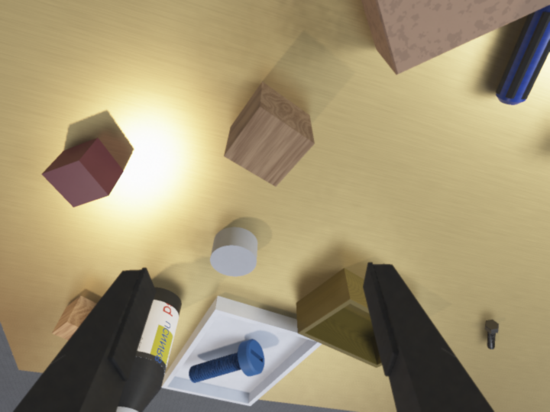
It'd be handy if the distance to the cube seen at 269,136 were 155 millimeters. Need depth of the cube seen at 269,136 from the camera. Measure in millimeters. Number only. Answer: 199
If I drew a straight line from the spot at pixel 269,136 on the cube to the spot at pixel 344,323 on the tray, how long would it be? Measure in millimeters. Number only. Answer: 266
